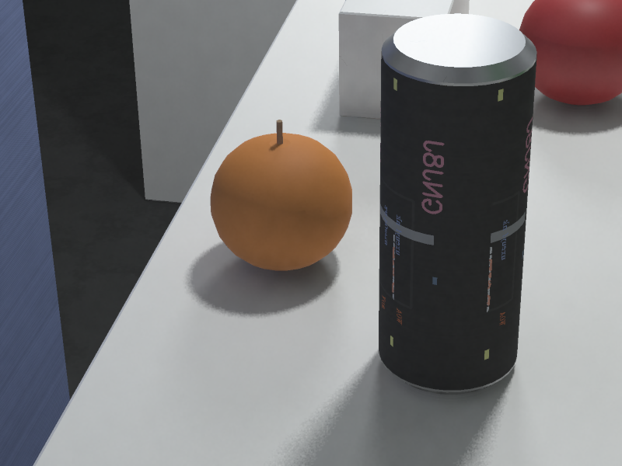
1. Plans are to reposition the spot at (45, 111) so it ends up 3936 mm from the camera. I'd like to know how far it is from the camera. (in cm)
About 246.1 cm
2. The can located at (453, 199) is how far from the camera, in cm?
About 52.9 cm
